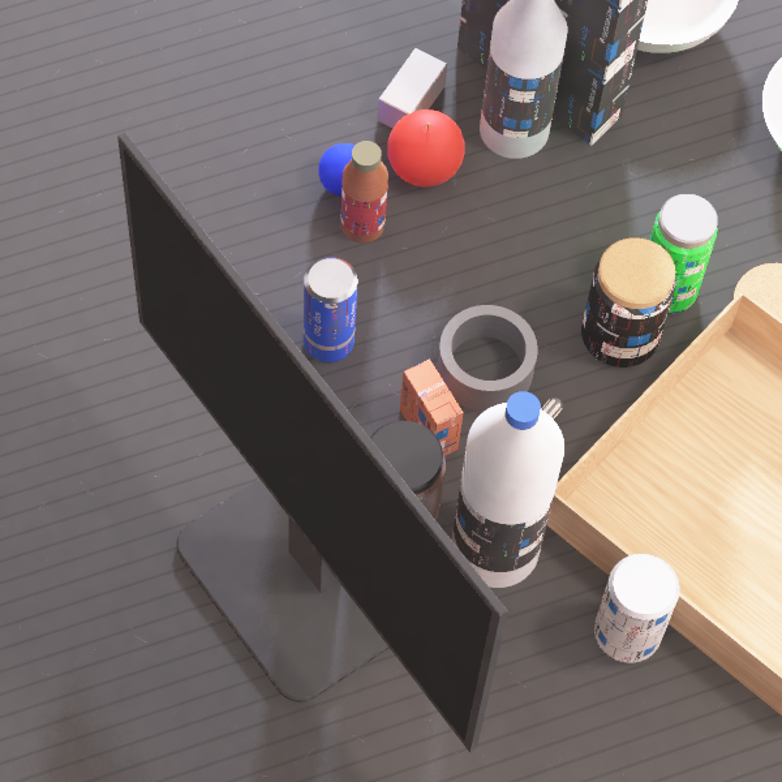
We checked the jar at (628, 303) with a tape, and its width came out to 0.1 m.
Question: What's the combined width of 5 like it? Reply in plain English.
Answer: That comes to 0.5 m.

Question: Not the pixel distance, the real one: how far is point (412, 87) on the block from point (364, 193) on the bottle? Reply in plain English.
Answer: Measured point to point, point (412, 87) on the block and point (364, 193) on the bottle are 0.23 m apart.

